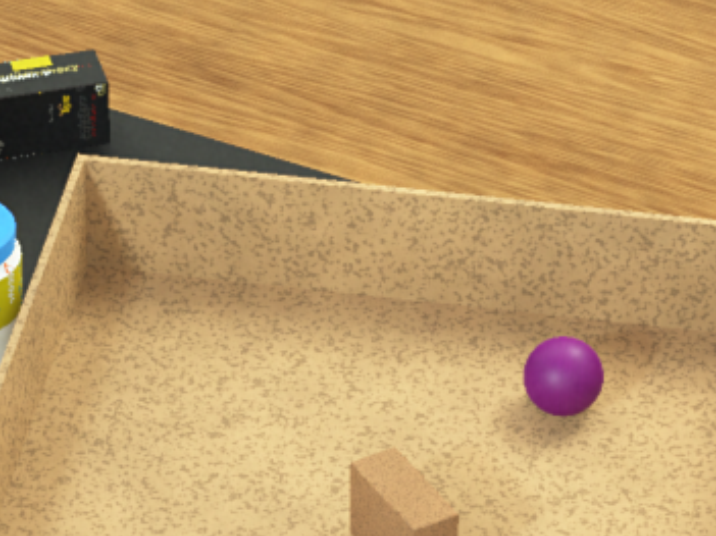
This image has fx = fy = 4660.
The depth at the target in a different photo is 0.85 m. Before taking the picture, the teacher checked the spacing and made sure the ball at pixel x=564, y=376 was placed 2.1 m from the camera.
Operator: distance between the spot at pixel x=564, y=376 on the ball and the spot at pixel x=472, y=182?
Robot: I get 1.39 m.
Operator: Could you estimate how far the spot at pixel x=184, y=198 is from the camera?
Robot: It's 2.18 m away.
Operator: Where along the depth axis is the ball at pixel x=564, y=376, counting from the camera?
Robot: It's 2.1 m, as stated.
